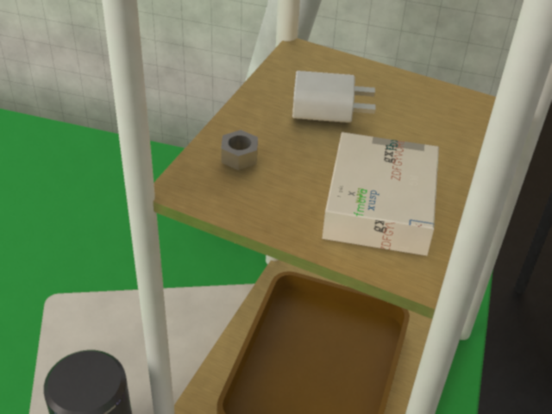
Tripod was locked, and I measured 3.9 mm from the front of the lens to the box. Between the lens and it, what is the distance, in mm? It looks closer to 519 mm, so I'd double-check that 3.9 mm.
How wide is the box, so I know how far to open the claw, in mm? 68 mm
